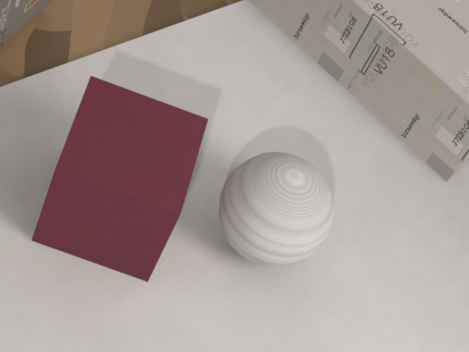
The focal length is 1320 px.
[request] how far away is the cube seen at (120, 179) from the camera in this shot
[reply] ~44.8 centimetres
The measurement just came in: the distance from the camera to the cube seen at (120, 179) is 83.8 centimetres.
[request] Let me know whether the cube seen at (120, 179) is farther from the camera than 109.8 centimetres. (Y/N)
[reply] N
